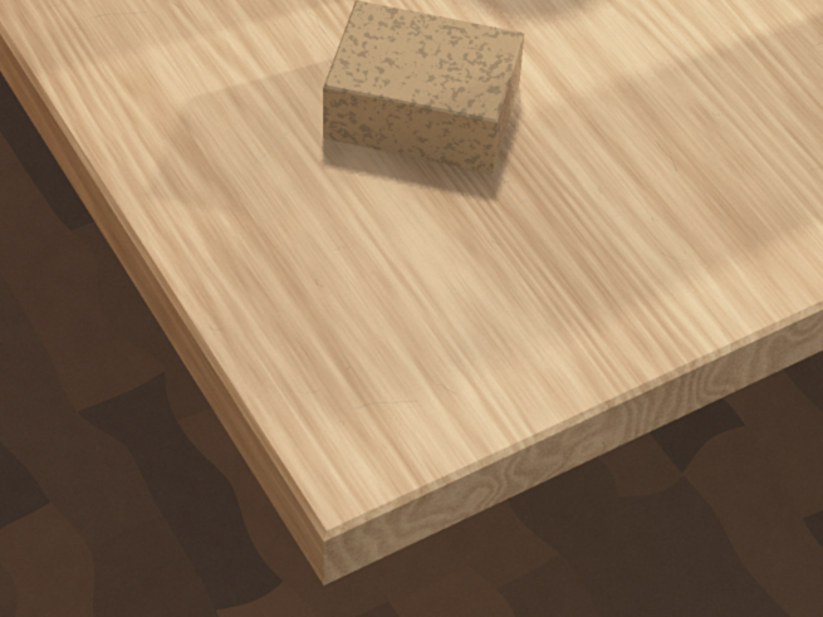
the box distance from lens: 83 cm
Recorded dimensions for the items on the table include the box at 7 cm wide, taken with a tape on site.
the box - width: 7 cm
